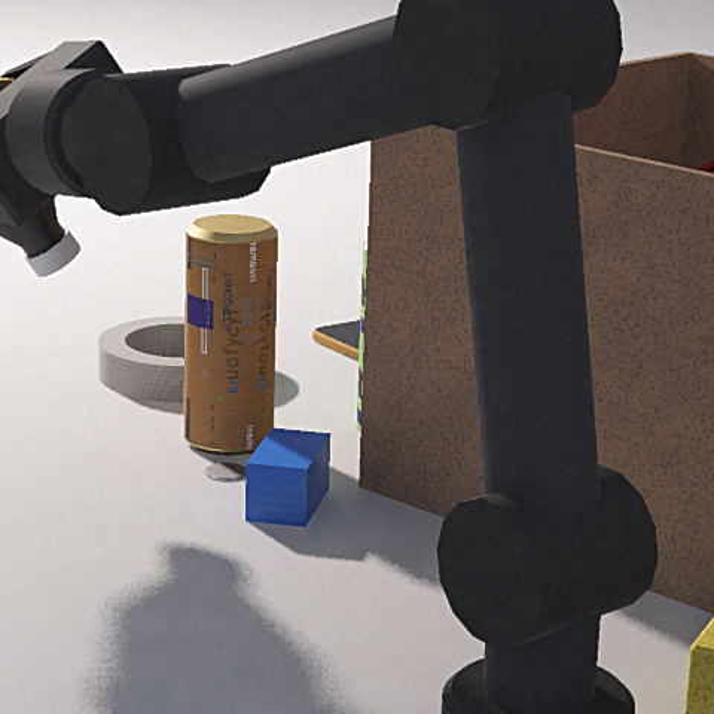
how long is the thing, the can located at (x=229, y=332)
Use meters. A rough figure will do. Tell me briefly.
The span of the can located at (x=229, y=332) along its longest direction is 0.14m.
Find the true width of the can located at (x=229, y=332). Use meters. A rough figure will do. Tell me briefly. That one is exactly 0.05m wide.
Width-wise, the can located at (x=229, y=332) comes in at 0.05m.
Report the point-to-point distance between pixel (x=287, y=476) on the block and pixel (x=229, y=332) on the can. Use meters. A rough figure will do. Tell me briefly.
Straight-line distance, pixel (x=287, y=476) on the block to pixel (x=229, y=332) on the can: 0.11m.
